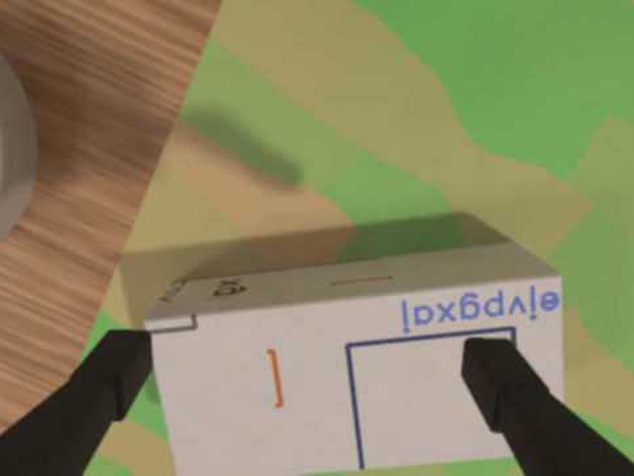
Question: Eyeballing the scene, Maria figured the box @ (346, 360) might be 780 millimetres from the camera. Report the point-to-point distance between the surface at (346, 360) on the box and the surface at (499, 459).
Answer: Approximately 103 millimetres.

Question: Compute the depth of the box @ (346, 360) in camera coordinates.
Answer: Approximately 180 millimetres.

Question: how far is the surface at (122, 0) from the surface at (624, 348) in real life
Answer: Approximately 232 millimetres.

